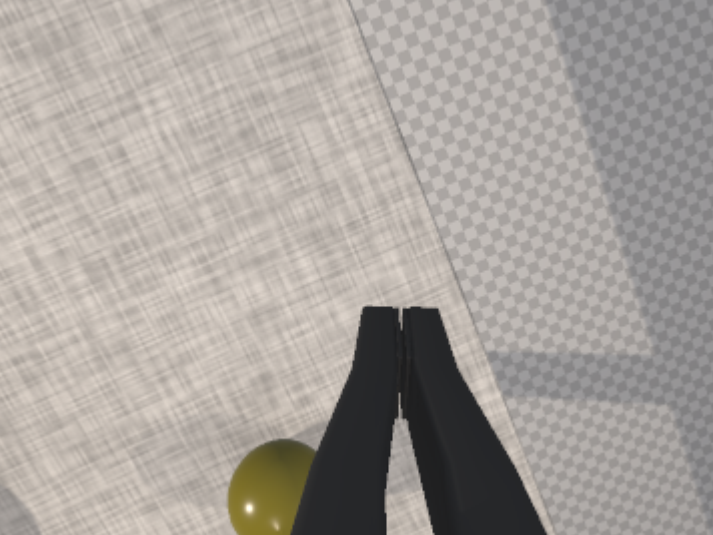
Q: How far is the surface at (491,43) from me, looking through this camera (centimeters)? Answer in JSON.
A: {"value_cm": 108.6}
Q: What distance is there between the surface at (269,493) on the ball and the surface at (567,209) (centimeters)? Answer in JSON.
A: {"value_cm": 106.7}
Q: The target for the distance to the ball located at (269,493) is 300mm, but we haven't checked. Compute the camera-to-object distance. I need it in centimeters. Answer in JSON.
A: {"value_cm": 28}
